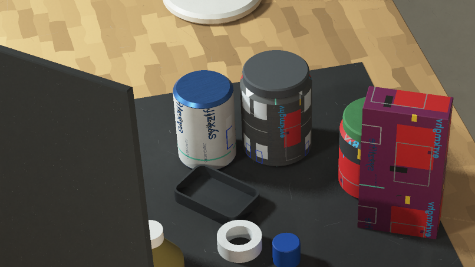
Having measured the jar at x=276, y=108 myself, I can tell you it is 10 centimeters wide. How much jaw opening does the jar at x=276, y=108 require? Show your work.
Physical size ≈ 10.0 cm (as stated)
No estimate is needed, so the answer is 10.0 cm.
